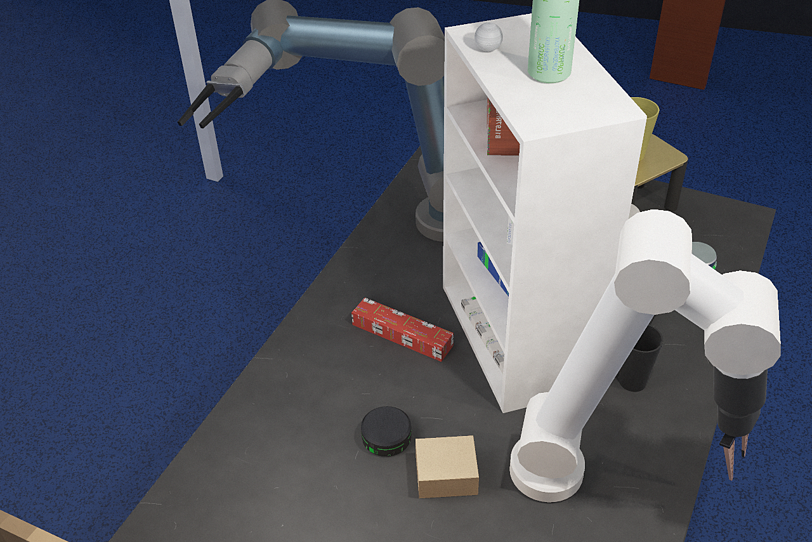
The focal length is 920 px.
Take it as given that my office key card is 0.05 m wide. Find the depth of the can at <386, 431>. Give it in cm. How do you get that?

Physical size ≈ 8.4 cm
Opposite edges: (361, 431), (411, 431)
Apparent size = 411 - 361 = 50 px
Depth = focal length × physical size / apparent size = 920 × 8.4 / 50 = 154.6 cm
